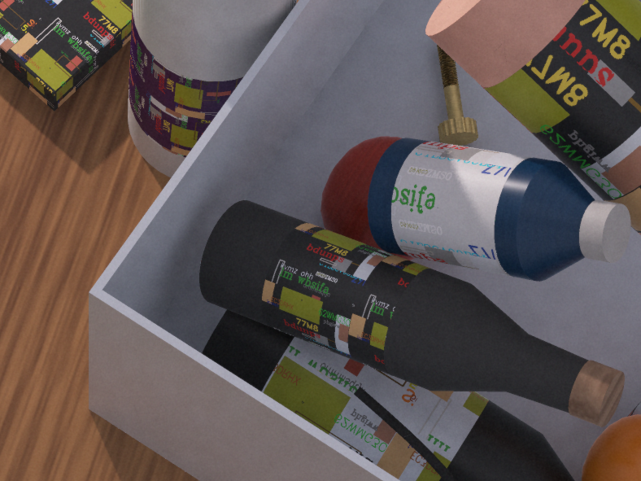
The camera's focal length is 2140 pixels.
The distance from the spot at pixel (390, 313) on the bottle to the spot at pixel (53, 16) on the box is 32.8 cm.
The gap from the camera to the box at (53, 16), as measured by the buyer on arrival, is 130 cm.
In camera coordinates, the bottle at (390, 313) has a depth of 110.4 cm.
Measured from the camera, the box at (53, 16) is 130 cm away.
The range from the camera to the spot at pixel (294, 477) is 111.5 cm.
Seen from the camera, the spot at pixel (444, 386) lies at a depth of 110.9 cm.
